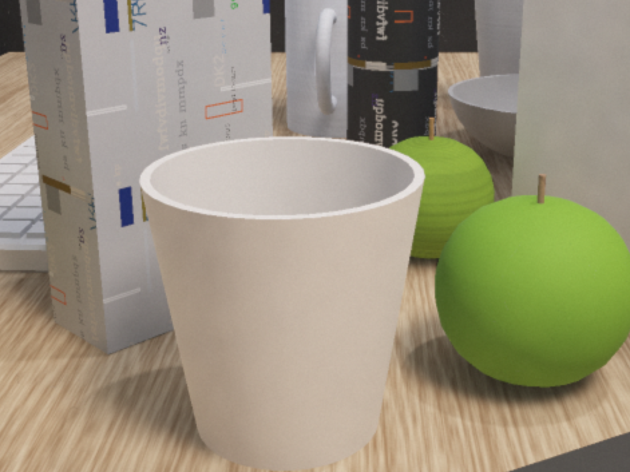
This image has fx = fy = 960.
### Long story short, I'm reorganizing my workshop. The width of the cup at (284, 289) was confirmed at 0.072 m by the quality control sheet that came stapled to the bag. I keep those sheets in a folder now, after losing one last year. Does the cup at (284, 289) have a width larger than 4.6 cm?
yep

